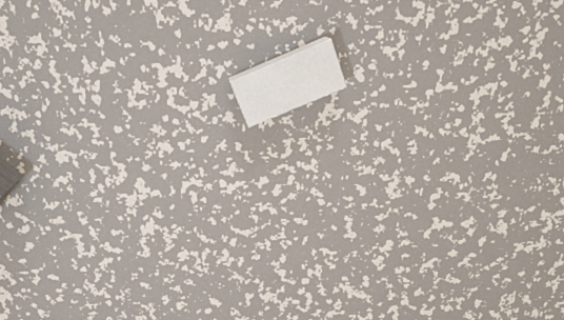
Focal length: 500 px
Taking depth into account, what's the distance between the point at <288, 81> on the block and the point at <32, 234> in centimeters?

roughly 26.9 cm

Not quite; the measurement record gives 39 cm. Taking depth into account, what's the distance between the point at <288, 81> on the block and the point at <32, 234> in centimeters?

39 cm, going by the figure you gave.

